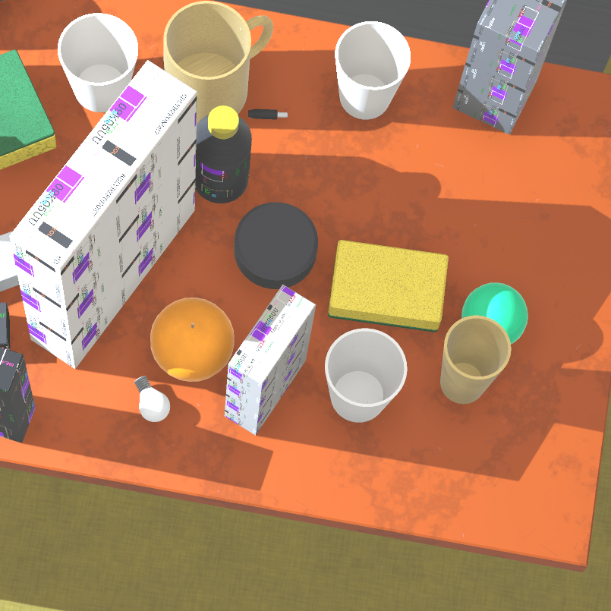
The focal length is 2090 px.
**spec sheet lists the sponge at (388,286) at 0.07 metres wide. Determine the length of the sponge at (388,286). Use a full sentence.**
Along its longest axis, the sponge at (388,286) measures 0.1 metres.

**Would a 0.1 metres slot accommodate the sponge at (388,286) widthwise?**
yes

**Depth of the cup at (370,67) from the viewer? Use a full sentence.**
Along the camera's viewing axis, the cup at (370,67) is 1.95 metres out.

